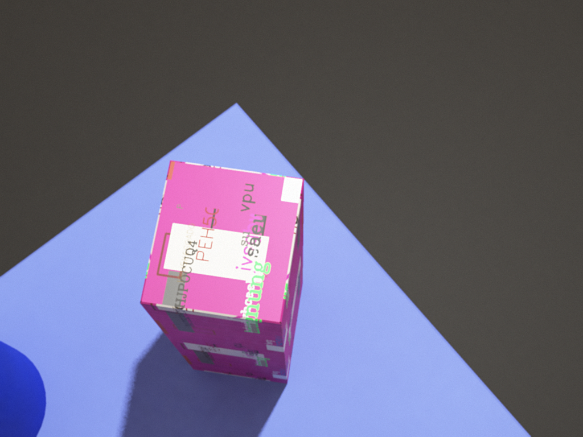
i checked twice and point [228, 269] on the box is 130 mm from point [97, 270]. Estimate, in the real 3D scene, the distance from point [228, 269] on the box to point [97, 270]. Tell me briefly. The answer is 130 mm.
